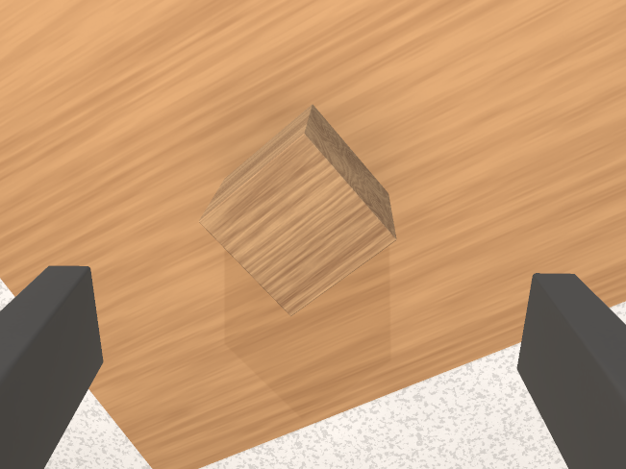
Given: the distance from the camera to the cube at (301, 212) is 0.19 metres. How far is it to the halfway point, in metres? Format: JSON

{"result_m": 0.095}

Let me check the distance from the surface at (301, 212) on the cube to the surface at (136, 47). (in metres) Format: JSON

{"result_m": 0.089}

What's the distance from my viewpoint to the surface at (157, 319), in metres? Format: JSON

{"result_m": 0.262}

